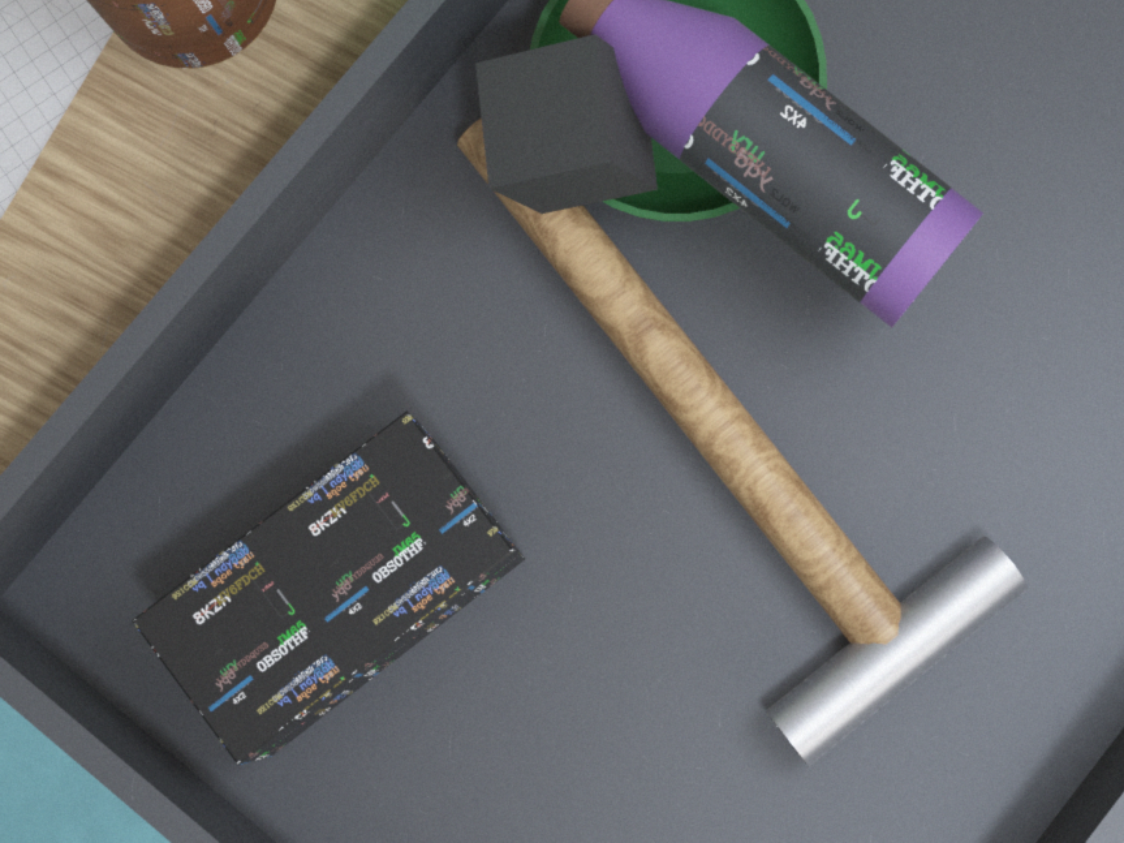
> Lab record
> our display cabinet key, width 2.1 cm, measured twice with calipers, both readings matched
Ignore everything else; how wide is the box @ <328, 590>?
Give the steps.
Depth ≈ 77.3 cm
Edges: (269, 515), (384, 666)
Size in the image = √((384 − 269)² + (666 − 515)²) = 190 px
Focal length ≈ 2090 px
Physical size = depth × size in the image ÷ focal length = 77.3 × 190 ÷ 2090 = 7.0 cm
